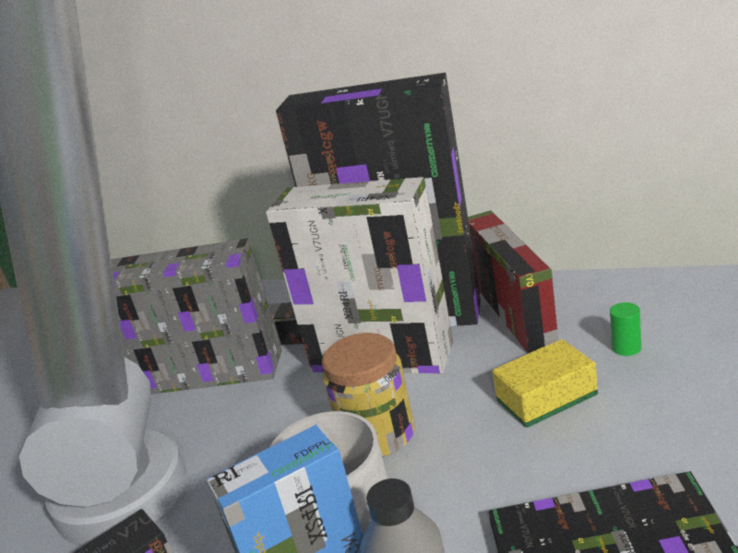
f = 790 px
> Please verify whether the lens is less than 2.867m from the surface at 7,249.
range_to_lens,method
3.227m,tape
No.
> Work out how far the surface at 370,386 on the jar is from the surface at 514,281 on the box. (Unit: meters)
0.203
